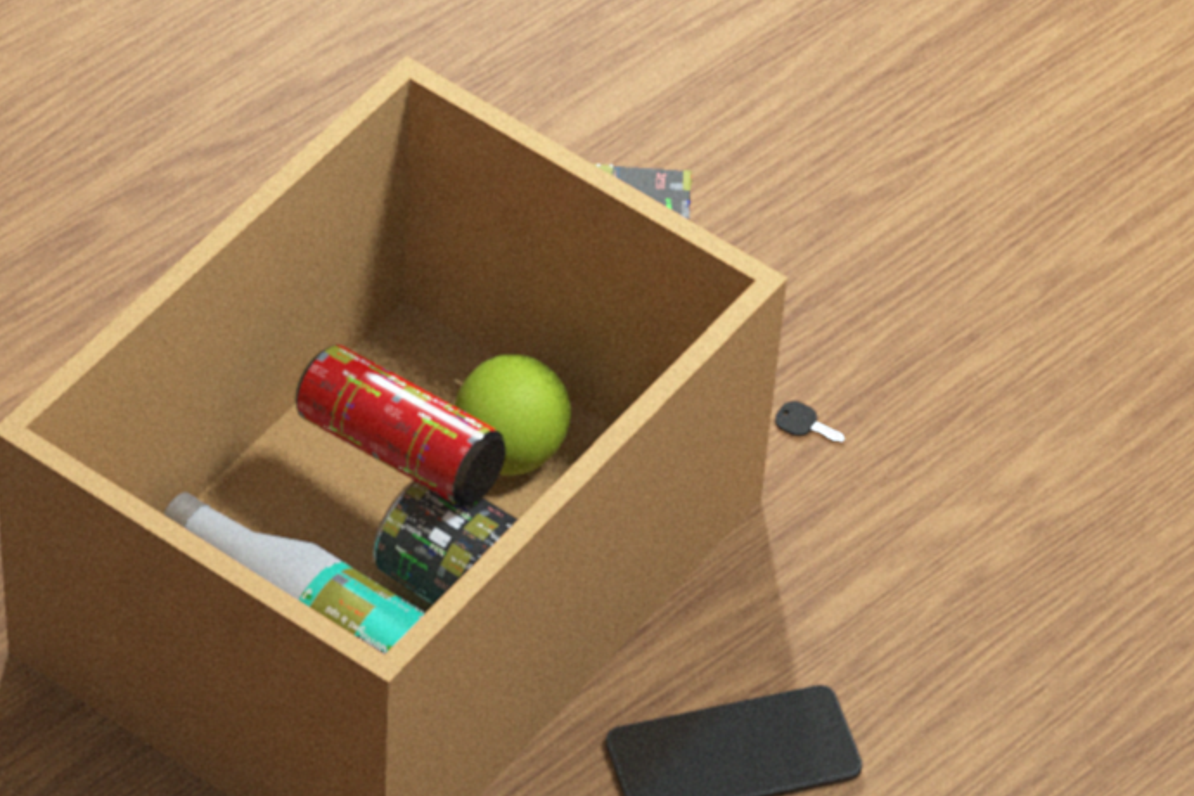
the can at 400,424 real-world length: 0.14 meters.
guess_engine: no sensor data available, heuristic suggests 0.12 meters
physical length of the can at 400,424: 0.14 meters.
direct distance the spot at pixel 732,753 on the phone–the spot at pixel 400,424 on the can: 0.29 meters.
